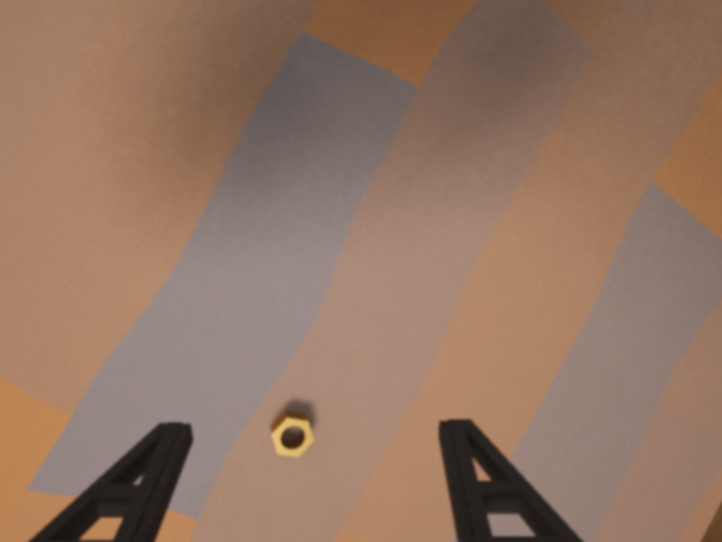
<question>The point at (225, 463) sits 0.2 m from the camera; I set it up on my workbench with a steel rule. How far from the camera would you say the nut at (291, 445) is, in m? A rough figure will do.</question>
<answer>0.2 m</answer>
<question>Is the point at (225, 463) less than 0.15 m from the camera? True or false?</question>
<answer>false</answer>
